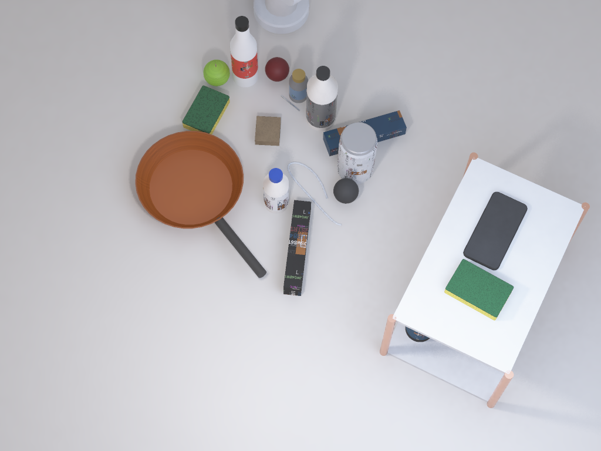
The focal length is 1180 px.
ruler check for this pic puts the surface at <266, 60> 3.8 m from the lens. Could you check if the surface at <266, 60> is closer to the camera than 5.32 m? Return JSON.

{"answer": true}

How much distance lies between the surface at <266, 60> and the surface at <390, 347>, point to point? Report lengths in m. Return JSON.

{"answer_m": 1.03}

